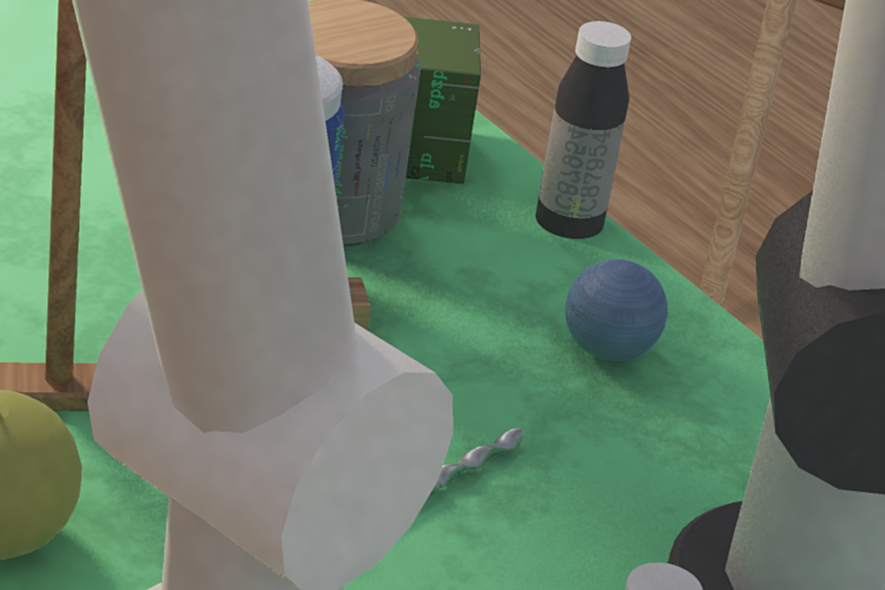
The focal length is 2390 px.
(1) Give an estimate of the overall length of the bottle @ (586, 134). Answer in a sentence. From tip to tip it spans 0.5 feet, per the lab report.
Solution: It's 0.5 feet long.
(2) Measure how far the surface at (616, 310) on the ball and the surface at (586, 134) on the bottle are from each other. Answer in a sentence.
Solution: I get 0.5 feet.
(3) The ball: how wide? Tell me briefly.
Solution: 0.2 feet
